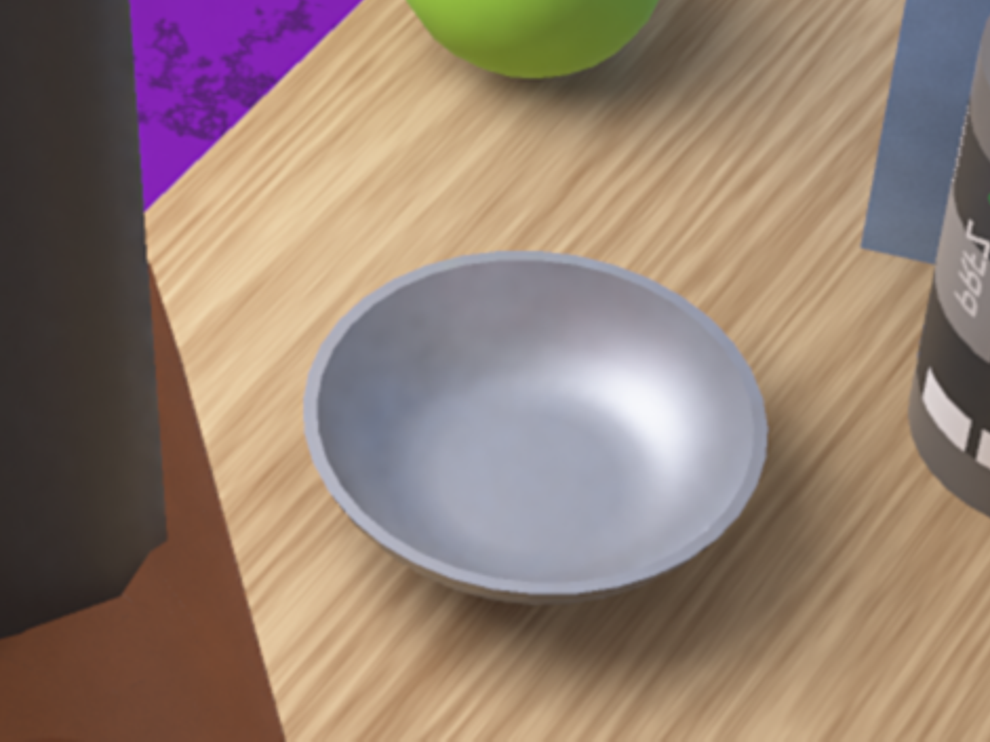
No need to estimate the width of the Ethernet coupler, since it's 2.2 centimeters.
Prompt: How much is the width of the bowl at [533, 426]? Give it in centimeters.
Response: 10.1

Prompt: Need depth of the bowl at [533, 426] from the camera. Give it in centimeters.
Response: 95.5

